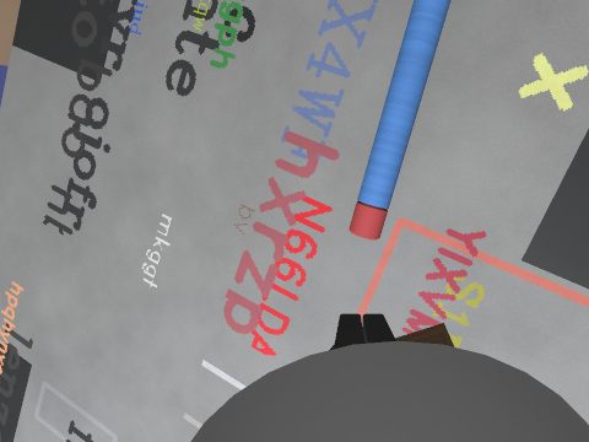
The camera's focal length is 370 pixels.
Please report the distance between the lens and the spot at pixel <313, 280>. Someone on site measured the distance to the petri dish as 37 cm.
17.6 cm
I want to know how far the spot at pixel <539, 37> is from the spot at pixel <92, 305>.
26.6 cm
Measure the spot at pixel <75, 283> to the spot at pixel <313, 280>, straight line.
15.6 cm
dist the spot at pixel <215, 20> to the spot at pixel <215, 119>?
4.8 cm
